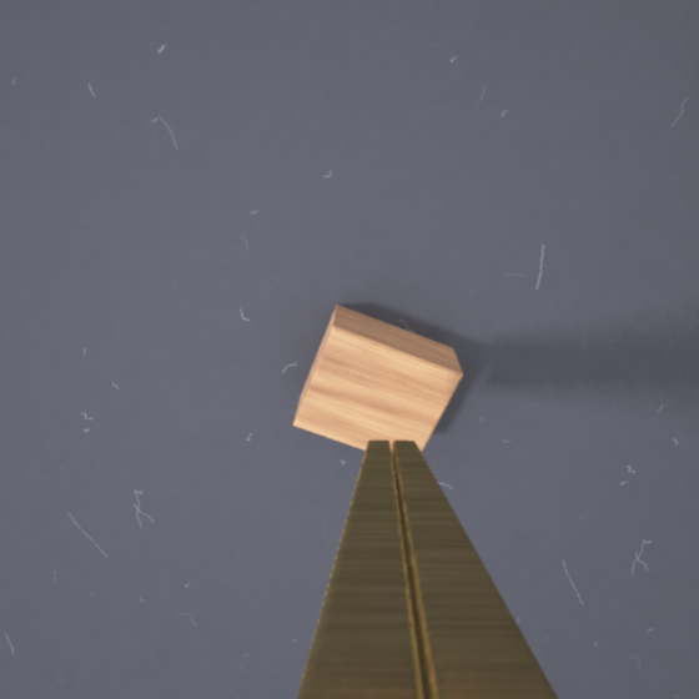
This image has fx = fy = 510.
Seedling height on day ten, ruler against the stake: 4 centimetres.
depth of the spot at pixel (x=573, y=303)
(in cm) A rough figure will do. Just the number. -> 15
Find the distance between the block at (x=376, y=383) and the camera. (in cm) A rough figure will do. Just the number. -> 14
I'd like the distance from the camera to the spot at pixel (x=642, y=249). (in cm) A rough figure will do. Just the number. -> 15
